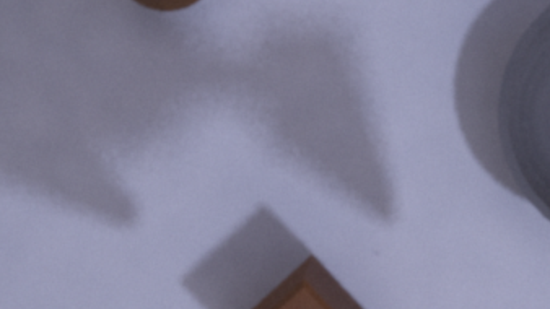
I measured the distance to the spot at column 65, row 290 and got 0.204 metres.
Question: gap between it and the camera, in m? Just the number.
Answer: 0.204

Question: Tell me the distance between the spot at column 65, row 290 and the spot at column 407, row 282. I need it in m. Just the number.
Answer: 0.128

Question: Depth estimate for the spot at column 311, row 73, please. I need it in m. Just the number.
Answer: 0.192

